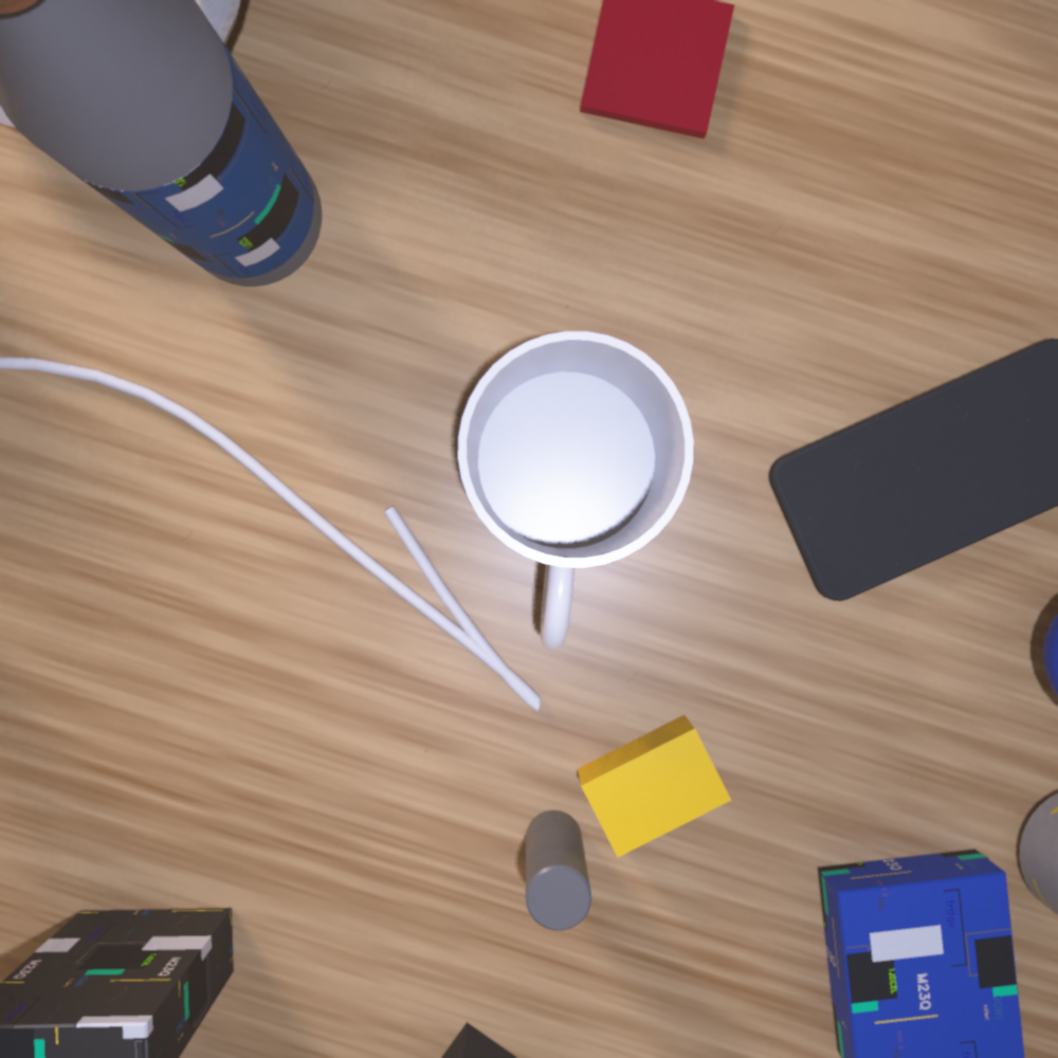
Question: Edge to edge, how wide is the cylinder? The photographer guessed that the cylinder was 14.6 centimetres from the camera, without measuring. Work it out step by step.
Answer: Depth ≈ 33.6 cm
Endpoints: (526, 870), (586, 870)
Span in pixels = 586 − 526 = 60 px
Focal length ≈ 850 px
Physical span = depth × span in pixels / focal length = 33.6 × 60 / 850 = 2.4 cm
